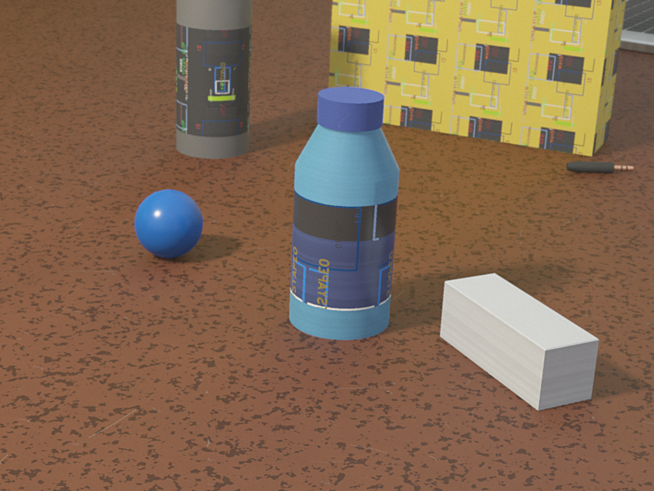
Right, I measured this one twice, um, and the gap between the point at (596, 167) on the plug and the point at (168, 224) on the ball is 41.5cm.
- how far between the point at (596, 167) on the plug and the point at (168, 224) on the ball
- Straight line: 41.5cm.
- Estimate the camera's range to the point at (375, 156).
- Depth: 69.4cm.
